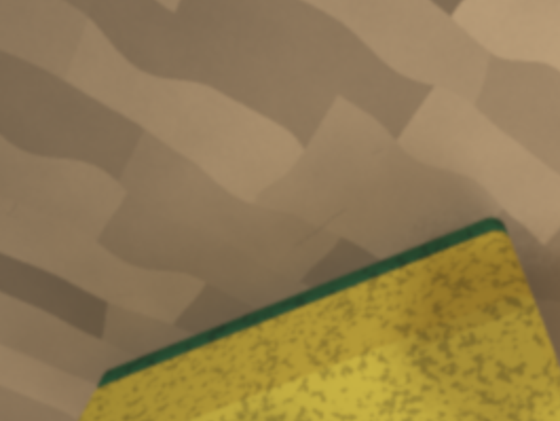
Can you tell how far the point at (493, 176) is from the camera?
139 millimeters
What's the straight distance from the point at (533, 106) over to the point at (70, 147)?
97 millimeters
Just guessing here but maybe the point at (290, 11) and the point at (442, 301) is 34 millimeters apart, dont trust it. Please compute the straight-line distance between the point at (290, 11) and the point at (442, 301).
63 millimeters
